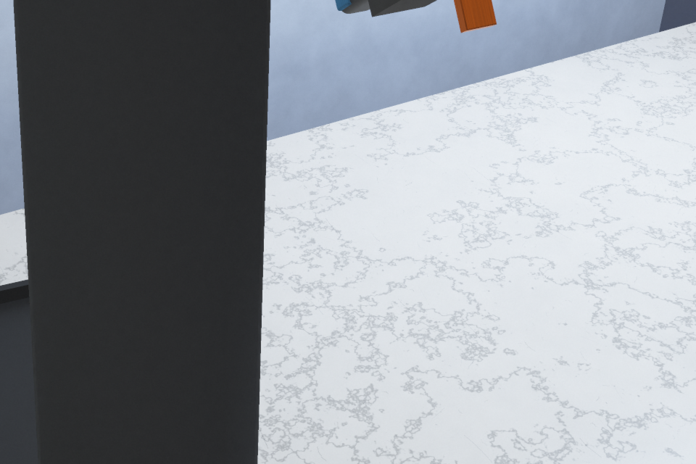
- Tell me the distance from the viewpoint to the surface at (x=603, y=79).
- 110.3cm
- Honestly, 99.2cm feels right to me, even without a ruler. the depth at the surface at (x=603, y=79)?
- 110.3cm
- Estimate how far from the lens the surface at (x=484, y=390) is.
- 57.9cm
